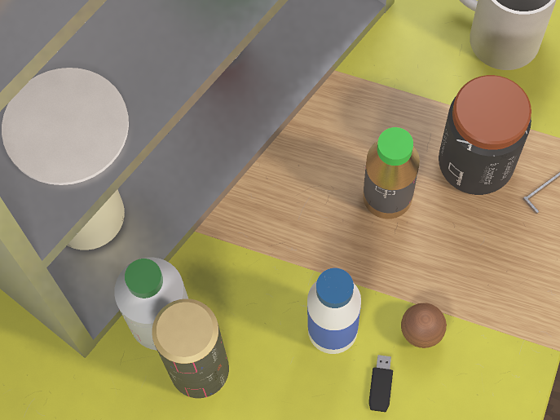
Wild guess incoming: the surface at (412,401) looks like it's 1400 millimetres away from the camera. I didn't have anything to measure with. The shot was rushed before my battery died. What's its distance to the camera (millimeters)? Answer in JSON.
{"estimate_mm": 1061}
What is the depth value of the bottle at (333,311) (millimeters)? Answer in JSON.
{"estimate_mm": 980}
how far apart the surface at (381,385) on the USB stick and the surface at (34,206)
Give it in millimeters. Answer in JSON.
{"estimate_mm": 356}
